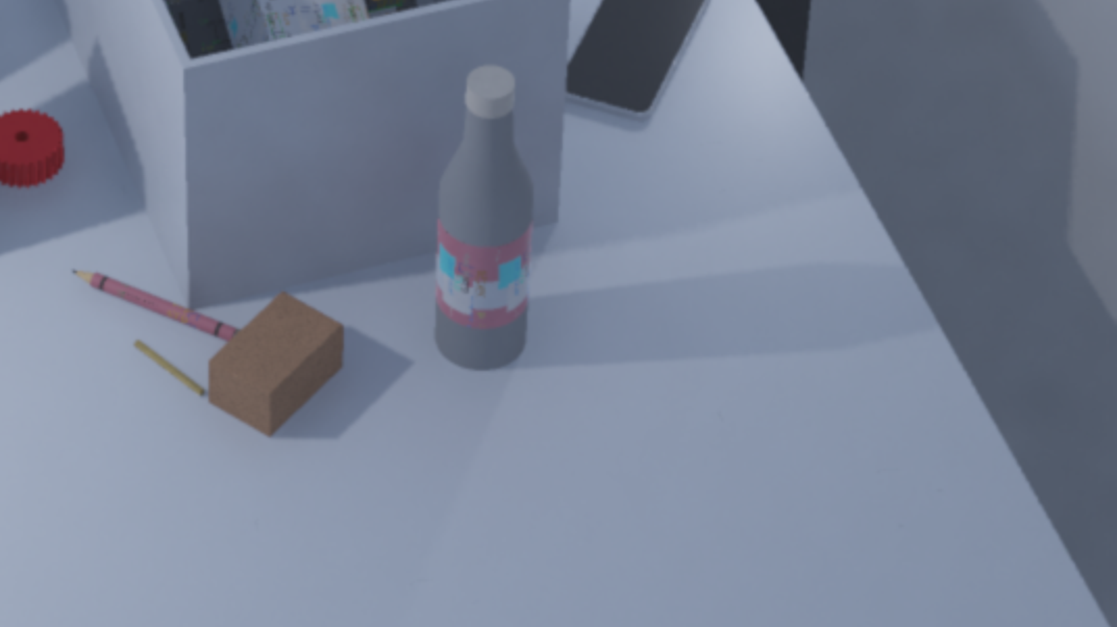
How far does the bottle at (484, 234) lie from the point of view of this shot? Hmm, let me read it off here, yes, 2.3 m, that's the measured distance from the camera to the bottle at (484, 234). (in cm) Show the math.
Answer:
Depth ~ 230.0 cm (your figure)
There's nothing to calculate: the depth is 230.0 cm.
